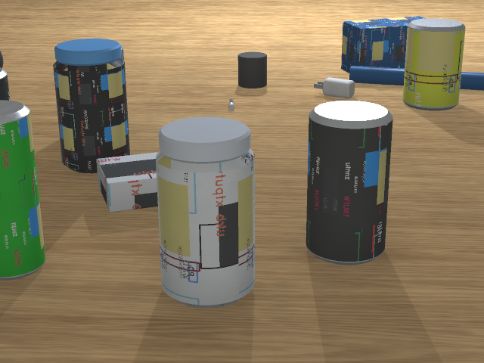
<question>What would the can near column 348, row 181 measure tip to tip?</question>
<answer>around 0.132 m</answer>
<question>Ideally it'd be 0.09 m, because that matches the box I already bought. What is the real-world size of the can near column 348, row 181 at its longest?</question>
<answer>close to 0.132 m</answer>
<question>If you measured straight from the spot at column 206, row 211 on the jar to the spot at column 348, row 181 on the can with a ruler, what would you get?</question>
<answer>About 0.128 m apart.</answer>
